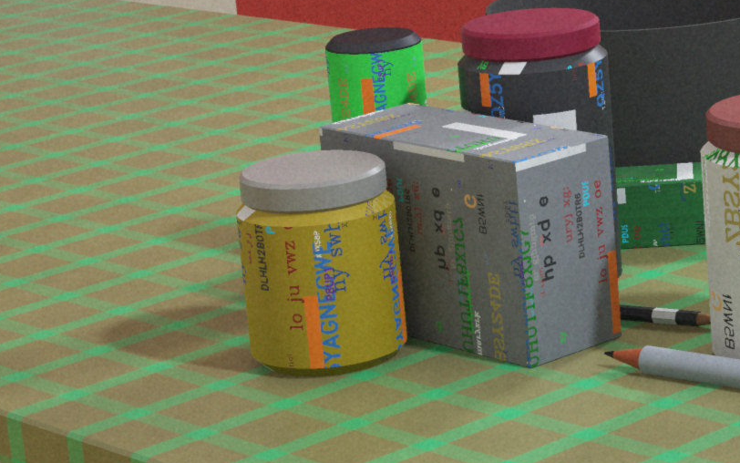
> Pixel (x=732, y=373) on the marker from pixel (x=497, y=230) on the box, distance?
0.5ft.
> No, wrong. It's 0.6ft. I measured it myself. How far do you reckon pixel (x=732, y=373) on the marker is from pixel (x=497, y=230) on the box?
0.6ft.
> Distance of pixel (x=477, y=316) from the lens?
5.8ft.
